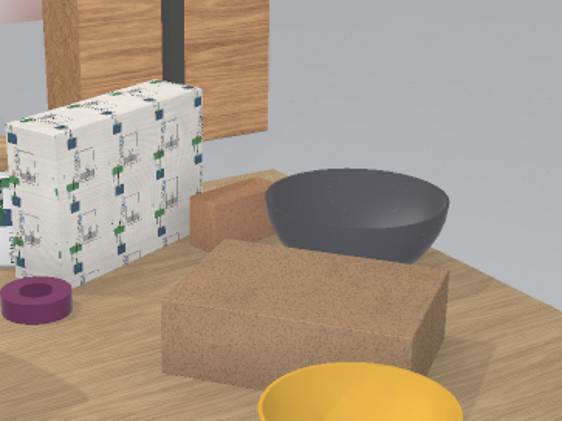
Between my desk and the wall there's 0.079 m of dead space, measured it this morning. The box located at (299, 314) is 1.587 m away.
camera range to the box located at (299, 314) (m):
1.587
